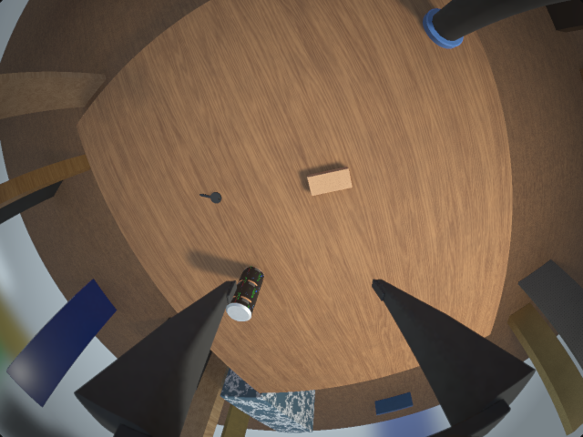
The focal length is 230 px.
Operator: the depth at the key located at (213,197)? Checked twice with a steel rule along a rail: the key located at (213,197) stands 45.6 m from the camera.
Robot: 45.6 m can't be right. It looks like about 45.6 centimetres.
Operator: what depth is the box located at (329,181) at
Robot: About 40.2 centimetres.
